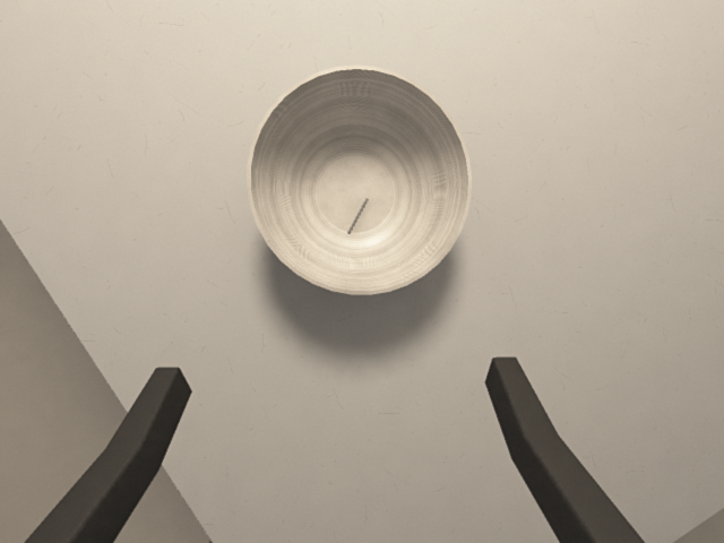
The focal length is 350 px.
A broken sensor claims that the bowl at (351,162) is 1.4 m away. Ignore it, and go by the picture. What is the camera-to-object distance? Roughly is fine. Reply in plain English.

The distance between the lens and the bowl at (351,162) is 0.33 m.

